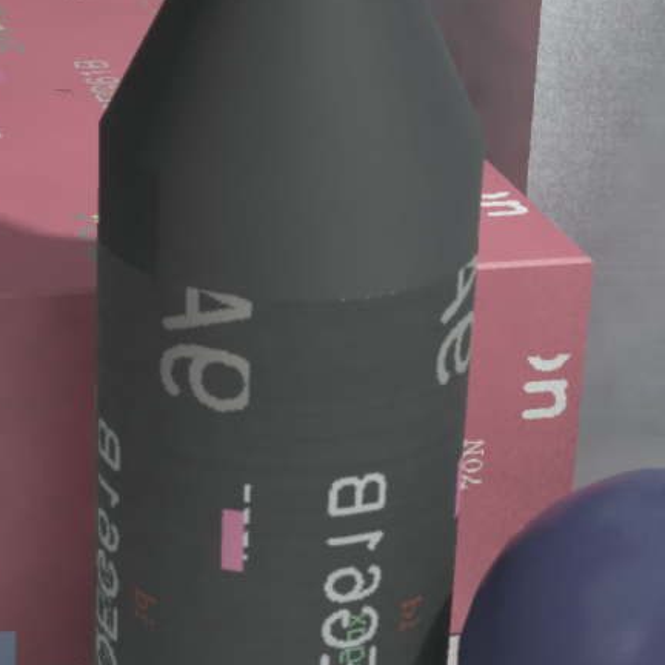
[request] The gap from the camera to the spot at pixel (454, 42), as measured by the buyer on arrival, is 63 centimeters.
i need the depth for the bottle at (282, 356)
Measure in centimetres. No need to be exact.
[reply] 36
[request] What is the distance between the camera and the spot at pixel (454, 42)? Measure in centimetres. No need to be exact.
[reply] 63
